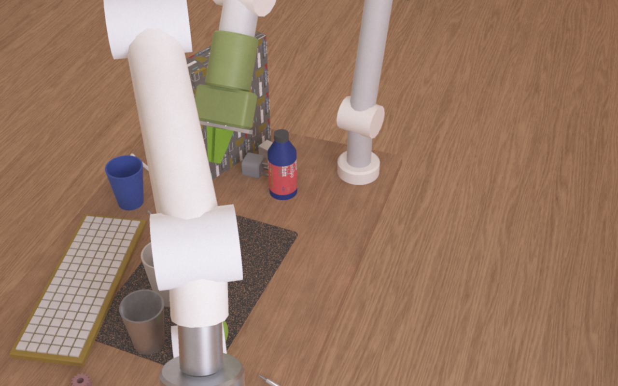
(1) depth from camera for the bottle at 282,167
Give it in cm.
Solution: 161.1 centimetres
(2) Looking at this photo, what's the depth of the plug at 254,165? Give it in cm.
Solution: 169.9 centimetres
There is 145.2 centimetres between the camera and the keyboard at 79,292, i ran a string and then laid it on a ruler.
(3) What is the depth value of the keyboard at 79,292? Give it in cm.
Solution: 145.2 centimetres
